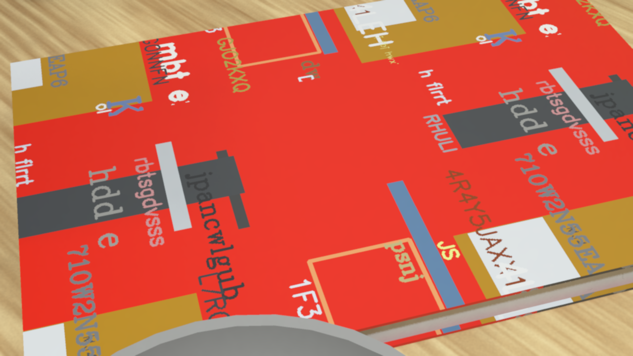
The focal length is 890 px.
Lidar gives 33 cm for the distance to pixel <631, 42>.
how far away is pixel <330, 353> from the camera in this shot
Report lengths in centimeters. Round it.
20
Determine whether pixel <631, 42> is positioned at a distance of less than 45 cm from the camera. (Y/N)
Y
